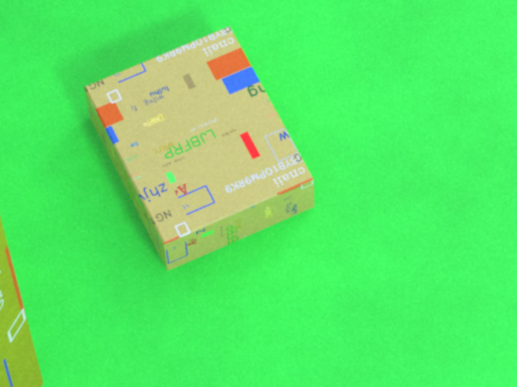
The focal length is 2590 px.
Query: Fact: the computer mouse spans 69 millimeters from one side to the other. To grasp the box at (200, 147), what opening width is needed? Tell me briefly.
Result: The physical width of the box at (200, 147) comes out to 73 millimeters.
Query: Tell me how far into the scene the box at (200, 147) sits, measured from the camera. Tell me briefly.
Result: The box at (200, 147) has a depth from the camera of 1112 millimeters.
